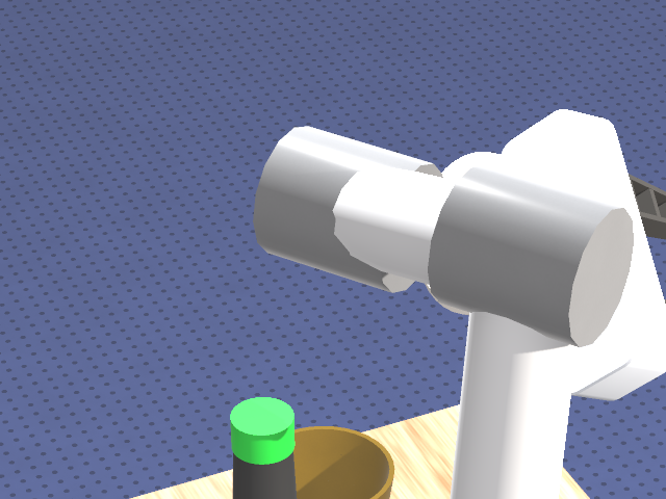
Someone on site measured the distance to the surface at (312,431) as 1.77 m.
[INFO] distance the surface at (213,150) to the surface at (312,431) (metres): 1.81
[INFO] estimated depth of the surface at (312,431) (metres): 1.77
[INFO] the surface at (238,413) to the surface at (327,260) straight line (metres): 0.22
